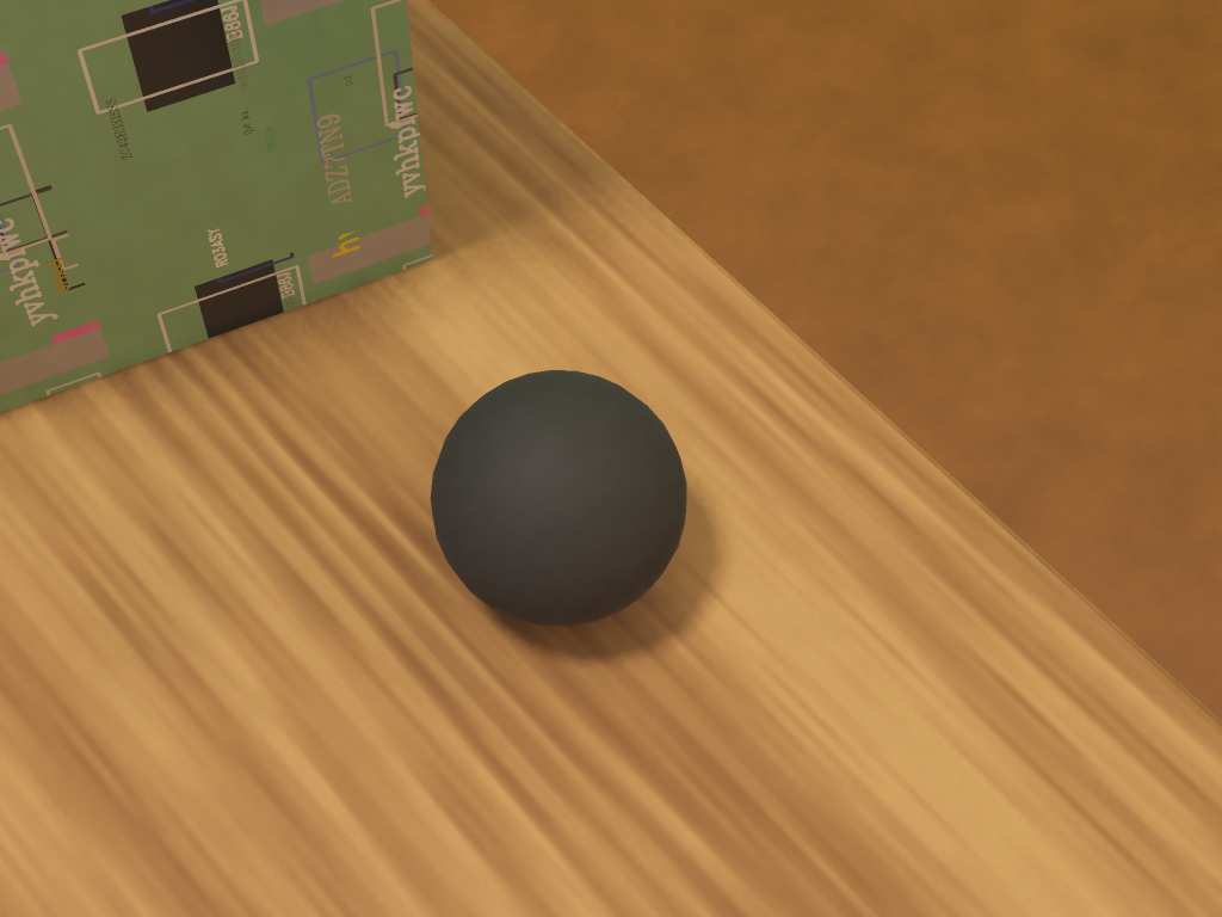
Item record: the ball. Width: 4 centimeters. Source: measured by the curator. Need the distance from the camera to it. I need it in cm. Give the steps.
Physical size ≈ 4.0 cm, as given
Endpoints: (431, 498), (685, 498)
Apparent size = 685 - 431 = 254 px
Focal length ≈ 2090 px
Depth = focal length × physical size / apparent size = 2090 × 4.0 / 254 = 32.9 cm
